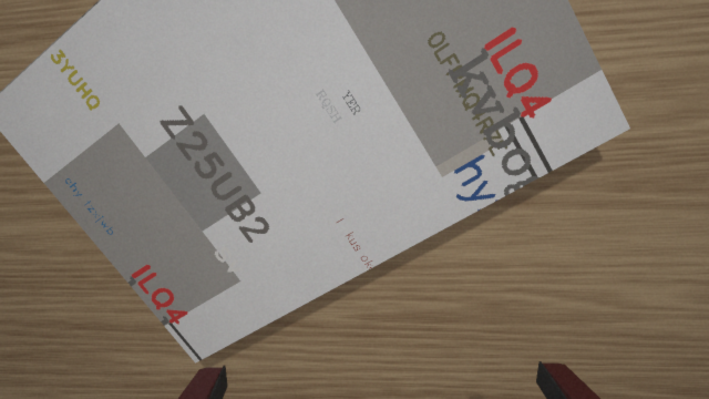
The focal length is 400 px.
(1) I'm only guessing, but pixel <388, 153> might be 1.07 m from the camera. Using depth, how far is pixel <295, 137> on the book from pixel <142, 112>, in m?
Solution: About 0.065 m
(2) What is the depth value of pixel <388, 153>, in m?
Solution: About 0.16 m
